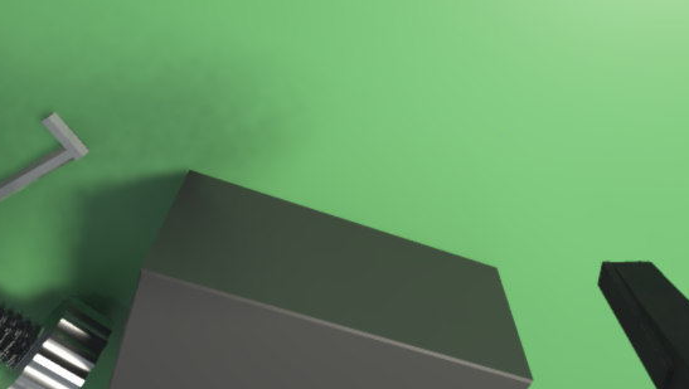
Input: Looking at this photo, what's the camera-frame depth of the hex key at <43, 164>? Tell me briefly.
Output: Depth: 221 mm.
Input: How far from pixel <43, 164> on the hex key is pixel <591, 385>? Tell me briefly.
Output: That's roughly 251 mm.
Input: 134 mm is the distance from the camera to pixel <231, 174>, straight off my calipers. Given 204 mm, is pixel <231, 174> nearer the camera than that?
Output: yes
